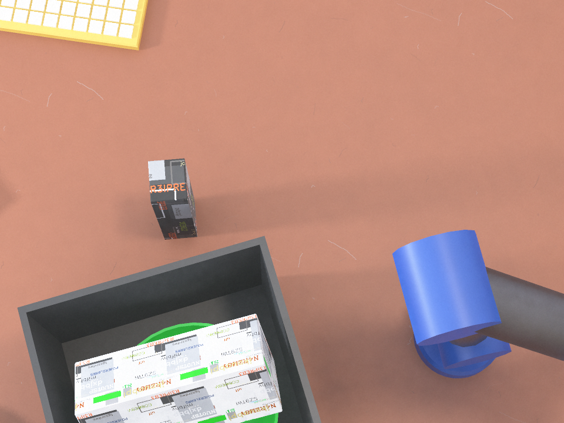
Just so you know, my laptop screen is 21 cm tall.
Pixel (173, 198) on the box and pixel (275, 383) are 23.2 cm apart.
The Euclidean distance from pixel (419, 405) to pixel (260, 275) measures 24 cm.
